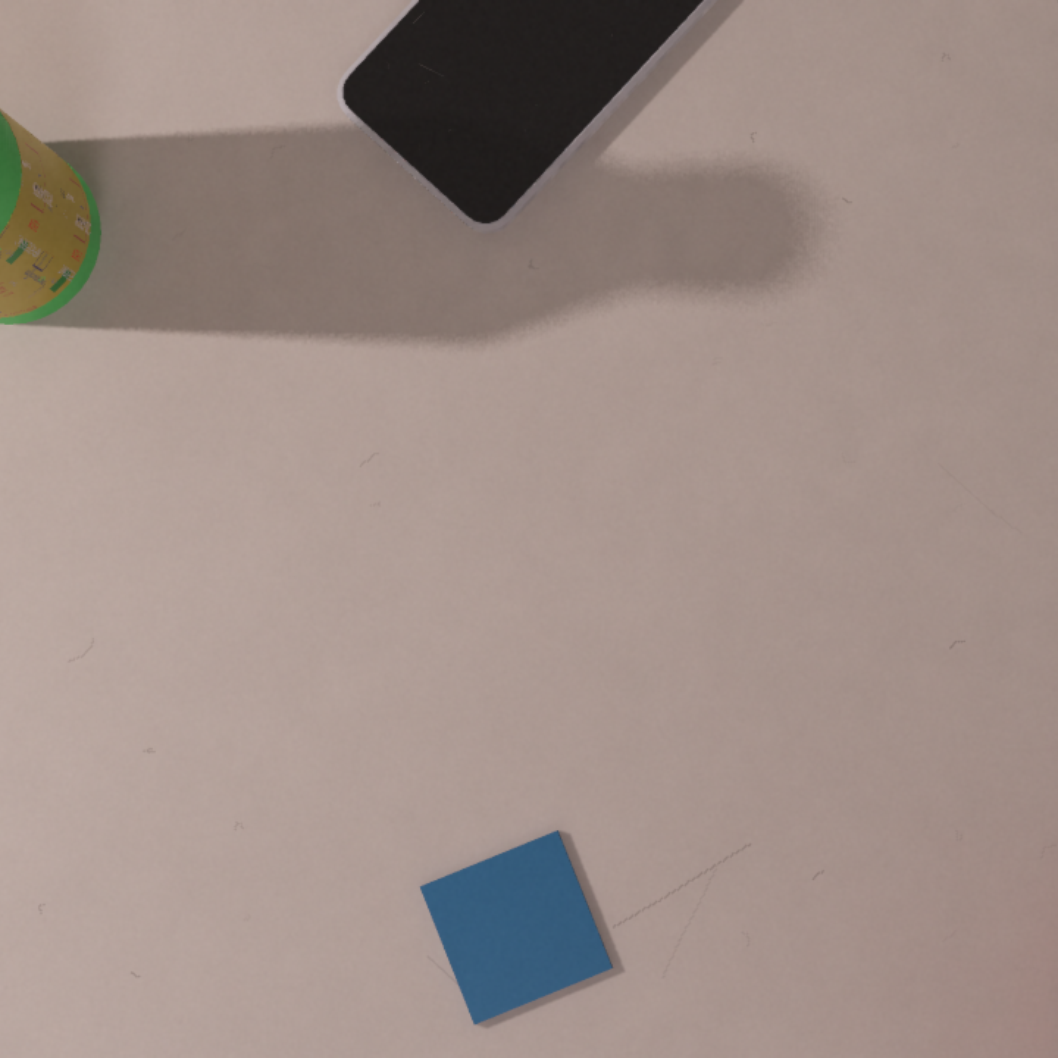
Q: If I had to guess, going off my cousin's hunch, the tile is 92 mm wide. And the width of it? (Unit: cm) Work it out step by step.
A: Distance ≈ 111.8 cm
Opposite edges: (447, 954), (585, 899)
Size in the image = sqrt((585 - 447)^2 + (954 - 899)^2) = 149 px
Focal length ≈ 3620 px
Physical size = distance * size in the image / focal length = 111.8 * 149 / 3620 = 4.6 cm
